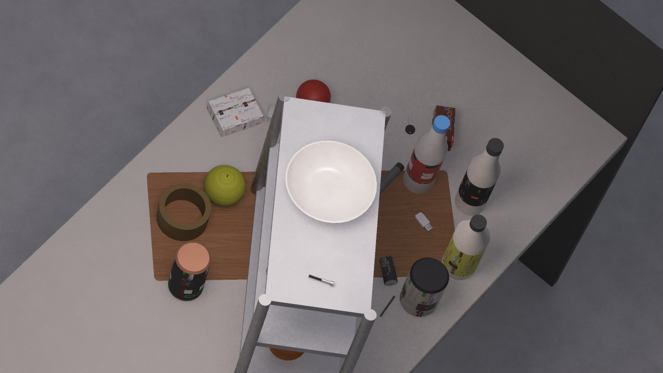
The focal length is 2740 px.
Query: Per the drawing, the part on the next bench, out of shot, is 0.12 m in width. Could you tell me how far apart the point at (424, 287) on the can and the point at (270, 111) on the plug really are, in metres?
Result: It's about 0.5 m.
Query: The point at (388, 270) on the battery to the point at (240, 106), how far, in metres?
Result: Looks like 0.43 m.
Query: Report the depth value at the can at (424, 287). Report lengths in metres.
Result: 5.03 m or so.
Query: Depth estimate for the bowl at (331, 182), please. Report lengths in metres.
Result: The depth is 4.8 m.
